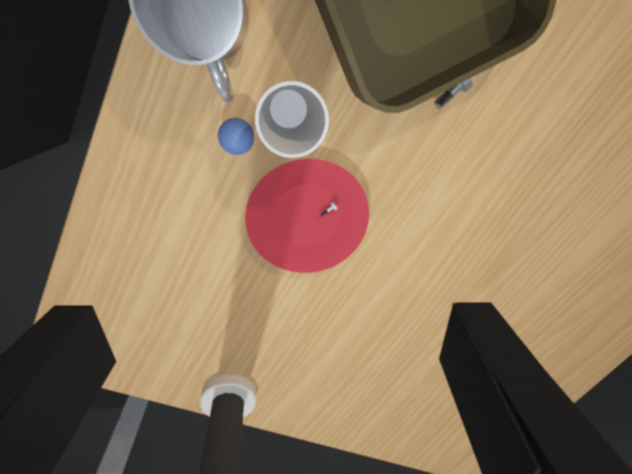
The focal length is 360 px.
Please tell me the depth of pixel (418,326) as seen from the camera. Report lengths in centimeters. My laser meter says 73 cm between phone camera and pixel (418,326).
73

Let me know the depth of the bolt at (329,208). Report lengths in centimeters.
57.3

